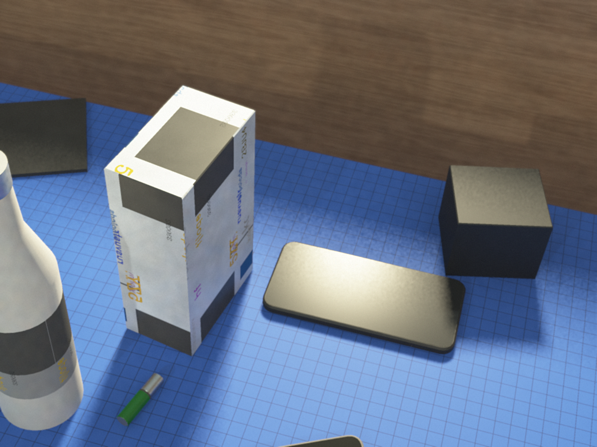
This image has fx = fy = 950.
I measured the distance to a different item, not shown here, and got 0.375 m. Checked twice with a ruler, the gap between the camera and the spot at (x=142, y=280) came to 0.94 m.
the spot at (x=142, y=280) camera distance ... 0.94 m
